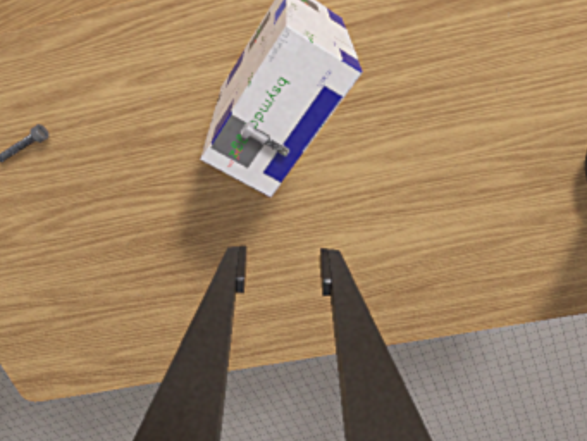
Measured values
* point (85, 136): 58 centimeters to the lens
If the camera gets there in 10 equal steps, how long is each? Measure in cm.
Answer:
5.8 cm
